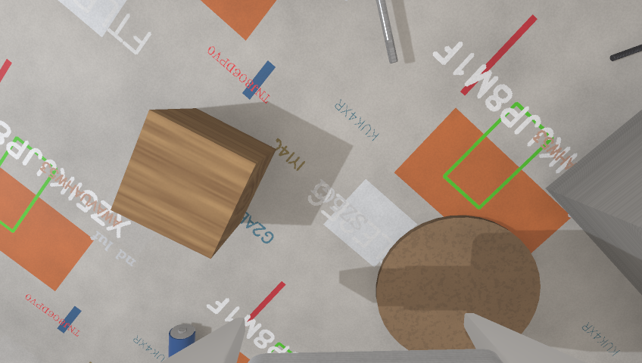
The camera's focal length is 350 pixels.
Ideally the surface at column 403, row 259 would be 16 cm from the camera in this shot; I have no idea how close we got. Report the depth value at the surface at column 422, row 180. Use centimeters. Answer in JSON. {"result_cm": 18.3}
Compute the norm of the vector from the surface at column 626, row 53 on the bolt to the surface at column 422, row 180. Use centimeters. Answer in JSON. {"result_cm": 10.7}
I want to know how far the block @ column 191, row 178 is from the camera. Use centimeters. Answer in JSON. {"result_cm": 14.1}
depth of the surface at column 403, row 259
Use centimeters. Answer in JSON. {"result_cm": 18.9}
